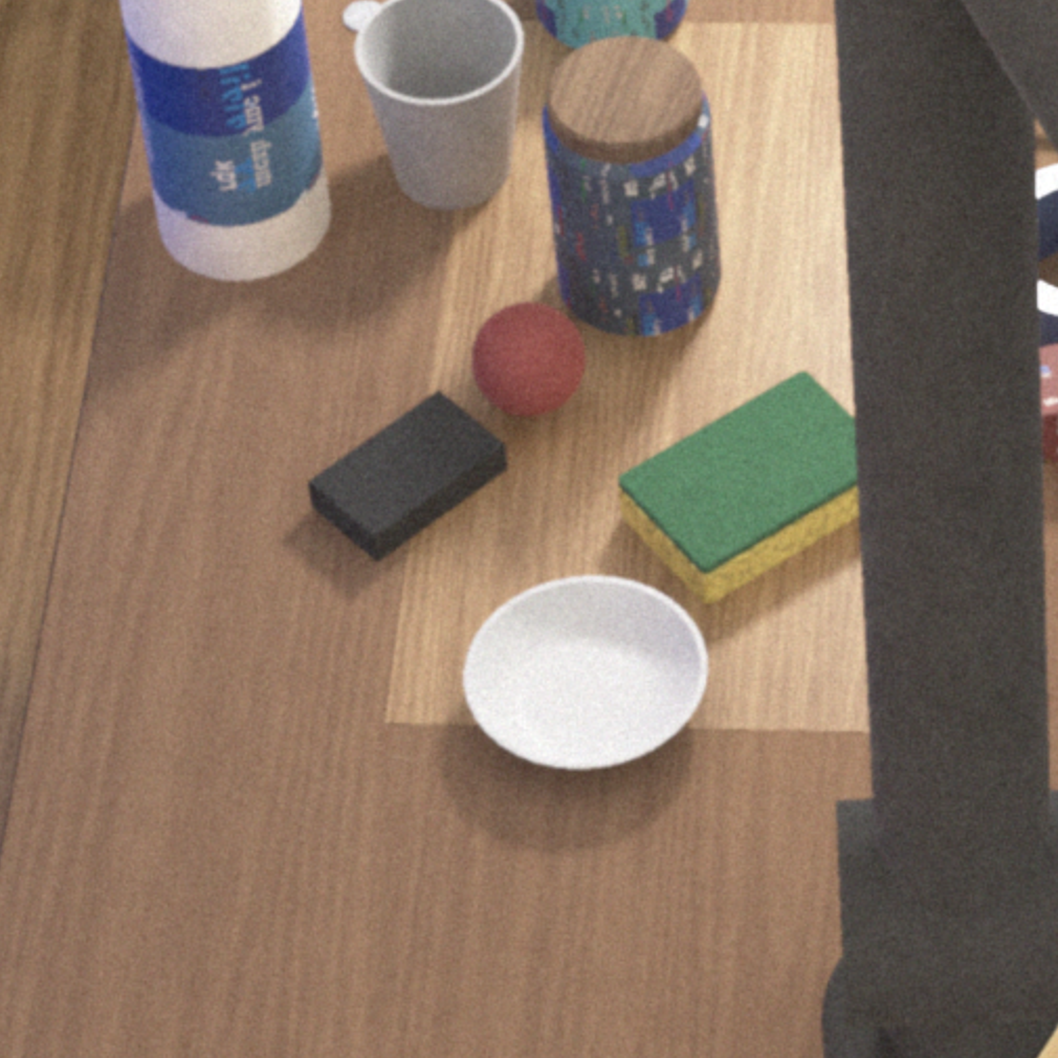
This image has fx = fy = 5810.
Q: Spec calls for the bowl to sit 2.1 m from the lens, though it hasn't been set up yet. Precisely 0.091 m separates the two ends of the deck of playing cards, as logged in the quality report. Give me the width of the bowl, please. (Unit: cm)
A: It measures about 11 centimeters.
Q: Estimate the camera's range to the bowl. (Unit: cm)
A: The depth is 277 centimeters.
